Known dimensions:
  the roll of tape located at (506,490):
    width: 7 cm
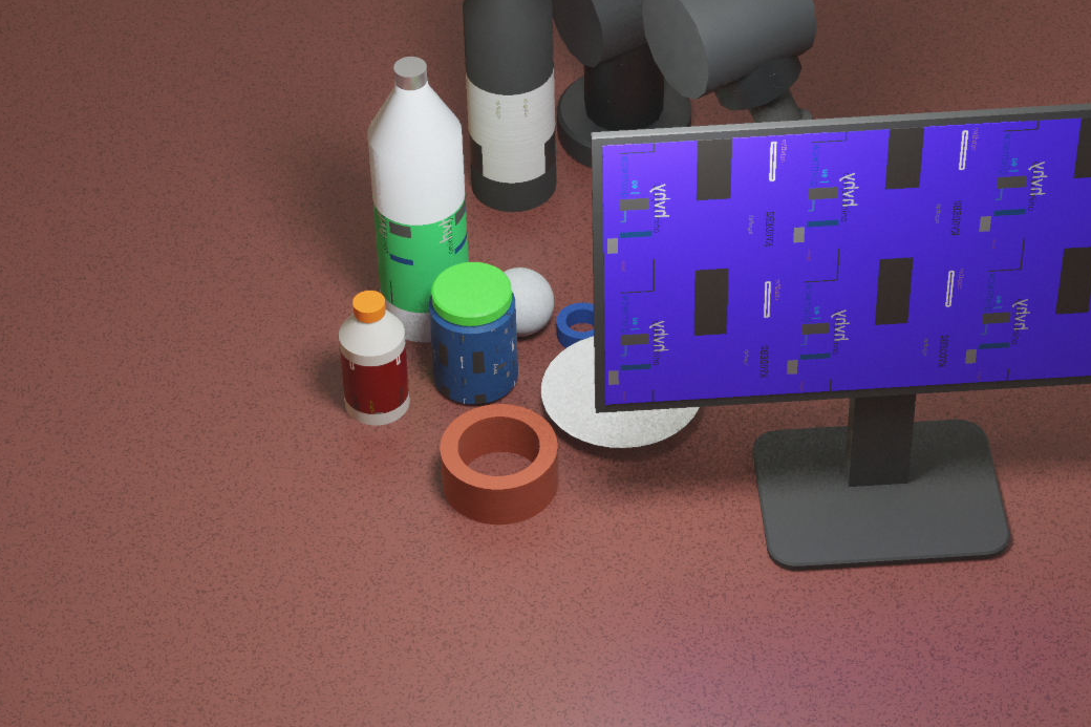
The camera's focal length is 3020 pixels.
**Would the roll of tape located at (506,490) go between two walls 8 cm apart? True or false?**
True.

